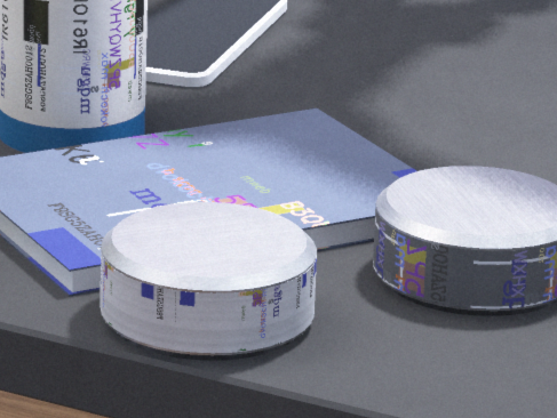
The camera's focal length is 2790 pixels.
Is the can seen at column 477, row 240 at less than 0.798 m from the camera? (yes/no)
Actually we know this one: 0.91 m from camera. No.
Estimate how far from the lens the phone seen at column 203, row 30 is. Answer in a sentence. That's 1.169 m.
